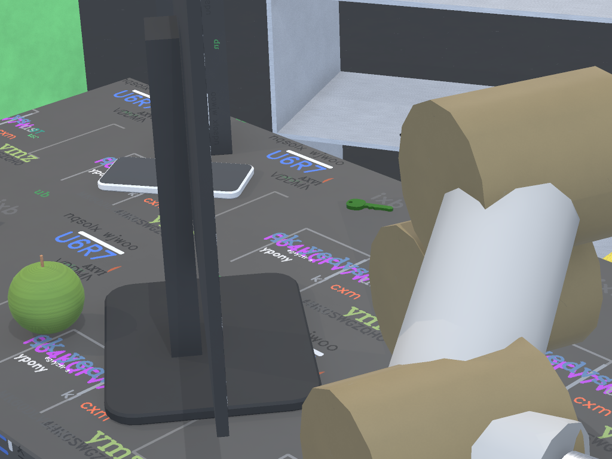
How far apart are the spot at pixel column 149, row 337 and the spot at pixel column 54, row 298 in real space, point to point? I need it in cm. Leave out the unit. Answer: 9
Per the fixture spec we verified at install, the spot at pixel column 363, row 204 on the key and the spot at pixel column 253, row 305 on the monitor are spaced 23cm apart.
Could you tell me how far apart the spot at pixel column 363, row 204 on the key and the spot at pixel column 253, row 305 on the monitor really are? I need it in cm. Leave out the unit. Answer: 23
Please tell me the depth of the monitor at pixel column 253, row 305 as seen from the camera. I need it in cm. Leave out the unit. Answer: 132
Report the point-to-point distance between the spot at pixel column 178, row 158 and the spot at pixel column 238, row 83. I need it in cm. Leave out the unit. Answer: 242
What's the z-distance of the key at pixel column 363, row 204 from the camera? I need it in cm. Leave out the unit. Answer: 151
